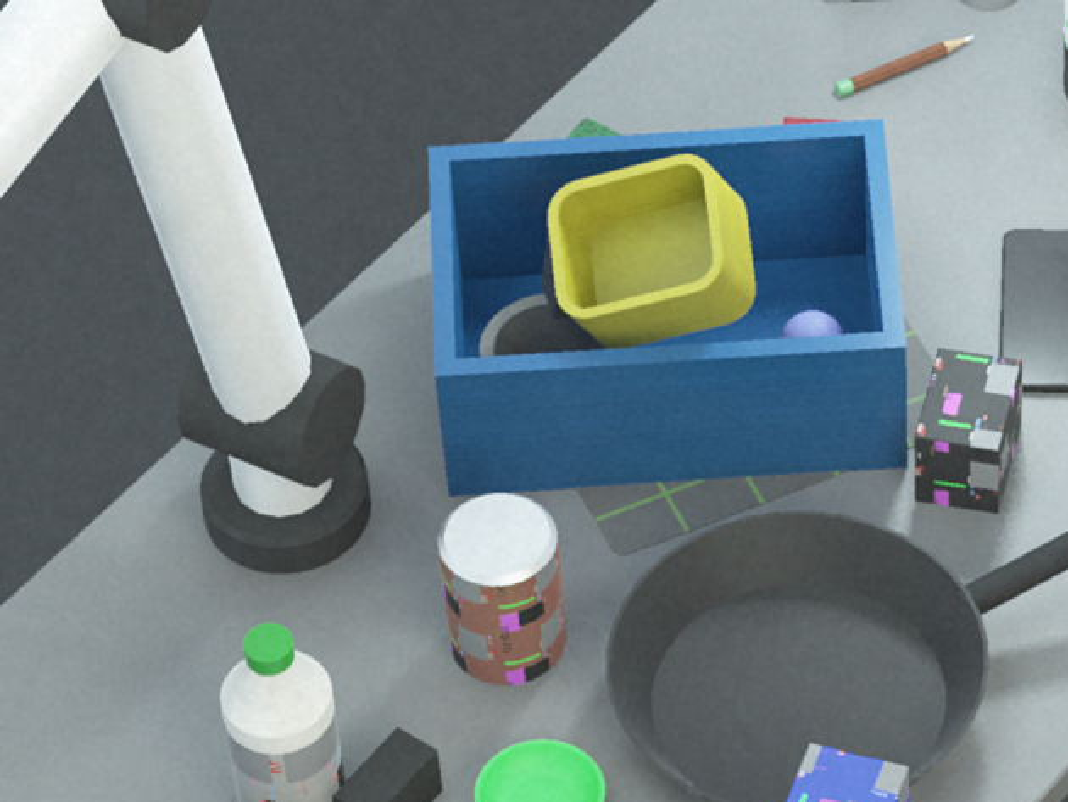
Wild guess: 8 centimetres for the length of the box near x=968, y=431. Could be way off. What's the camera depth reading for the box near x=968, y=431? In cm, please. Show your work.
Real size ≈ 9.9 cm
Edge pixels: (956, 505), (979, 354)
Apparent size = √((979 - 956)² + (505 - 354)²) = 153 px
Focal length ≈ 5420 px
Depth = focal length × real size / apparent size = 5420 × 9.9 / 153 = 350.7 cm
